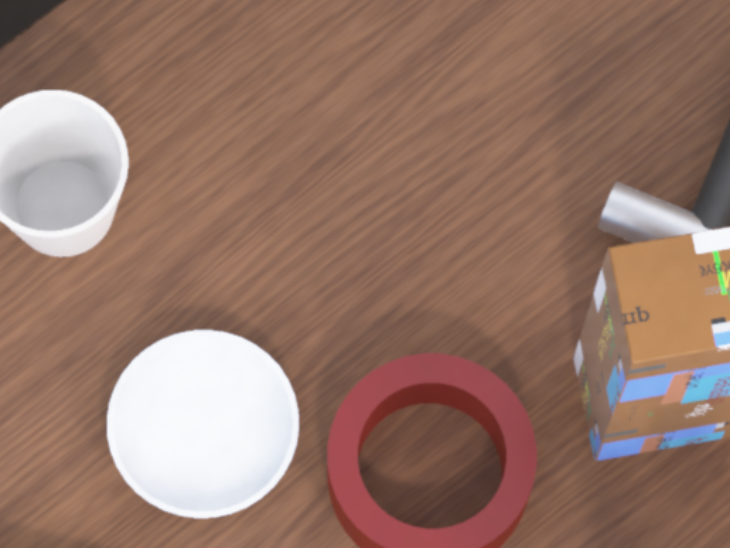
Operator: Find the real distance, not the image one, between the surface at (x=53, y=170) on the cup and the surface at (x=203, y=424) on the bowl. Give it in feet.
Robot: 0.5 ft.
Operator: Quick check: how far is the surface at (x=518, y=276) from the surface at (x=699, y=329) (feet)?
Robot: 0.8 ft.
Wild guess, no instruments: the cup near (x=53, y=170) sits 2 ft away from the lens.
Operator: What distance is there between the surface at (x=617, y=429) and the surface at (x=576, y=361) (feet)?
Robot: 0.3 ft.
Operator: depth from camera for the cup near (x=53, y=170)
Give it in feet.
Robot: 5.8 ft.
